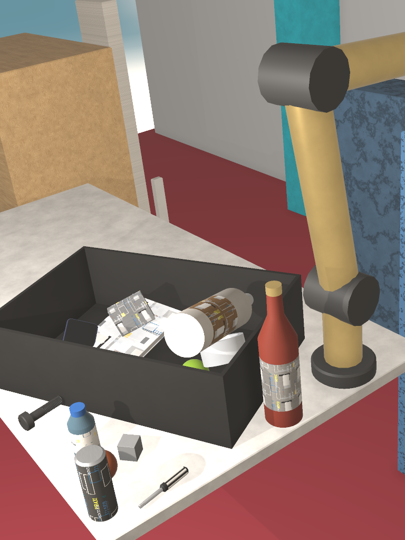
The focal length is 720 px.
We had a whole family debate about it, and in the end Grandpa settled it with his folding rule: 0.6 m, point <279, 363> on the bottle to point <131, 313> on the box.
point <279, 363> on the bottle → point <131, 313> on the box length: 0.6 m.
